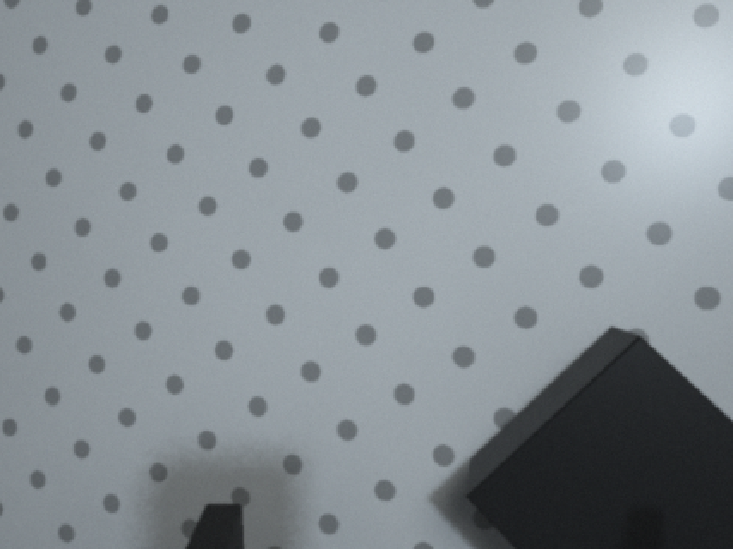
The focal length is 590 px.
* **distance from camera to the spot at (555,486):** 17.7 cm.
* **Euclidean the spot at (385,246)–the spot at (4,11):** 21.3 cm.
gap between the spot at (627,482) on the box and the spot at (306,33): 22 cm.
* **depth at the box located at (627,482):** 18.9 cm.
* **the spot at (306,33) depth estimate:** 26.4 cm.
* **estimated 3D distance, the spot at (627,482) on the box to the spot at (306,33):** 22 cm.
